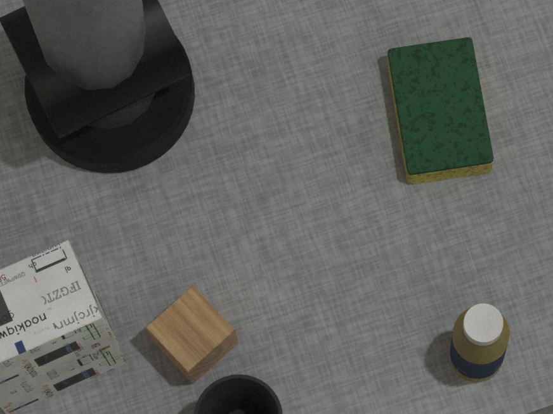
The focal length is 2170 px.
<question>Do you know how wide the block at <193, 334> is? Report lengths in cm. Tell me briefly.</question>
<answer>The block at <193, 334>: about 5 cm.</answer>
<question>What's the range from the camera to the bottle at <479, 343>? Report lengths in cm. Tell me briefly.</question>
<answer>Roughly 164 cm from the viewpoint.</answer>
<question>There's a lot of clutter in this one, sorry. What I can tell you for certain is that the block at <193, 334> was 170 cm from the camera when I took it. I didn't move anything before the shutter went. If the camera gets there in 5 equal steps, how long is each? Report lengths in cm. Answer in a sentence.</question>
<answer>Going by the figure you gave, it's 34 cm.</answer>
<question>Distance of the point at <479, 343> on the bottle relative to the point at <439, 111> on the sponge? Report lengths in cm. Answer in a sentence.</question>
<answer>It comes to 23 cm.</answer>
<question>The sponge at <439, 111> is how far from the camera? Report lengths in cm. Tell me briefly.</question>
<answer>Depth: 178 cm.</answer>
